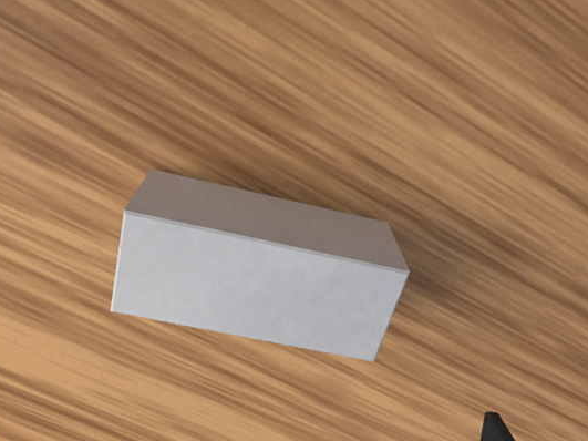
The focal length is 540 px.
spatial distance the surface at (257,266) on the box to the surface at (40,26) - 0.1 metres
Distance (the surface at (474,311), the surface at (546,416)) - 0.07 metres
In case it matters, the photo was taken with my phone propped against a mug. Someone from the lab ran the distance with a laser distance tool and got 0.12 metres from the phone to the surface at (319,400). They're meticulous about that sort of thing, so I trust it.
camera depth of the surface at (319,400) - 0.12 metres
